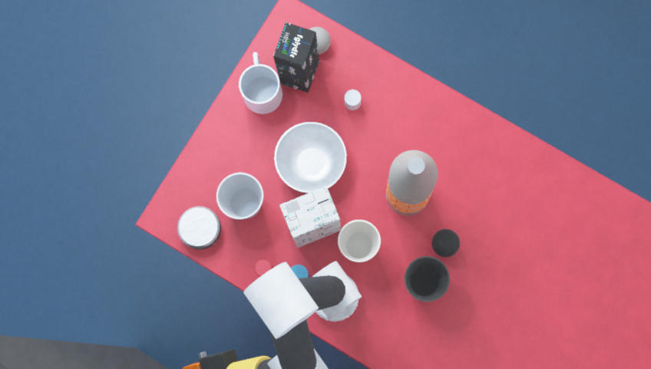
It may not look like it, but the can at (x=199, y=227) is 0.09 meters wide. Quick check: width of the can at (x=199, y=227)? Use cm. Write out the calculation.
Actual size = 9.0 cm (your figure)
Answer: 9.0 cm
